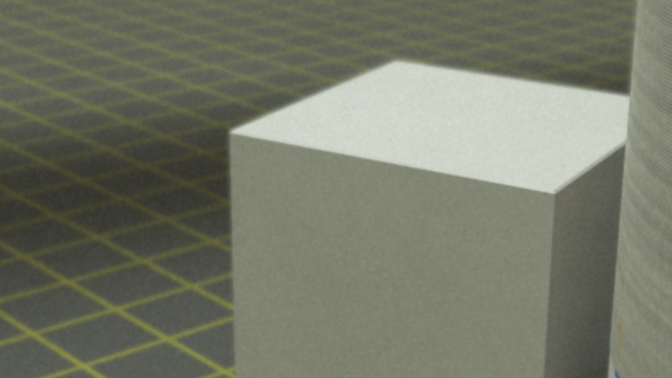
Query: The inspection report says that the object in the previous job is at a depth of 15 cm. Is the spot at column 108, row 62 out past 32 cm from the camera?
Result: yes
